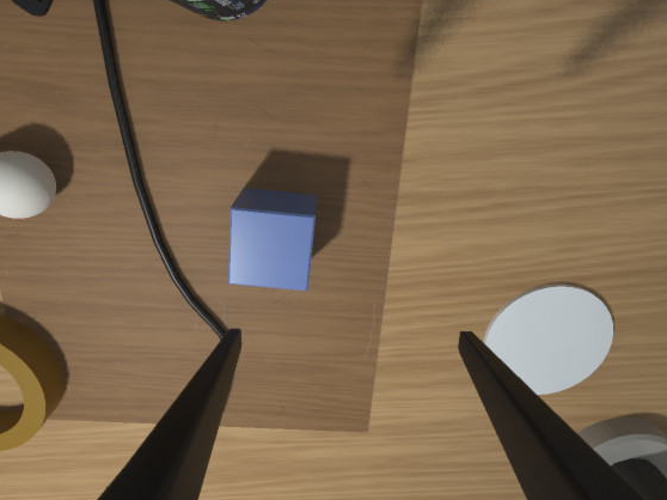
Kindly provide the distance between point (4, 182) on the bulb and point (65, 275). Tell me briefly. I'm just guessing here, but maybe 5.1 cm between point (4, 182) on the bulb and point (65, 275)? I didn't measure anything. Approximately 8.2 cm.
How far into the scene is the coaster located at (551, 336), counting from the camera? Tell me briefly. I'd say 31.9 cm.
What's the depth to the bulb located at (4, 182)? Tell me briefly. Depth: 23.2 cm.
